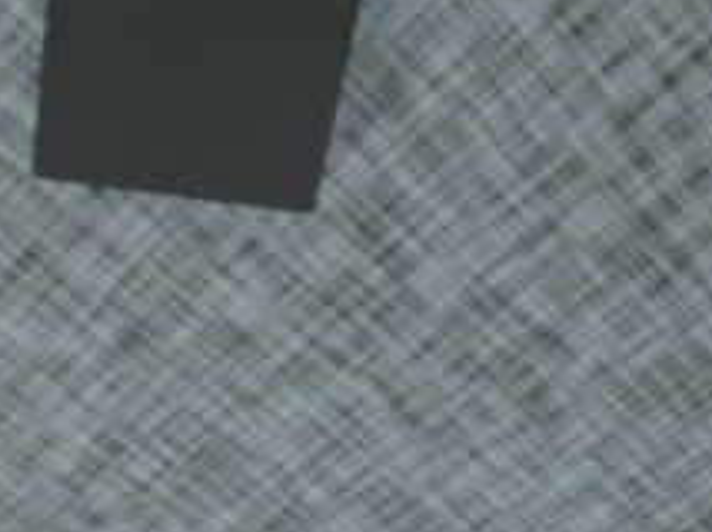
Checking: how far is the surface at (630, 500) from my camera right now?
293 millimetres
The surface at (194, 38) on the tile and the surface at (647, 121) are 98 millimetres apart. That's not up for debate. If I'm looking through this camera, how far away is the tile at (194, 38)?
214 millimetres
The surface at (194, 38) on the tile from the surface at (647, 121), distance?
98 millimetres
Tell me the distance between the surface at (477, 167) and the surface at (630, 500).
103 millimetres
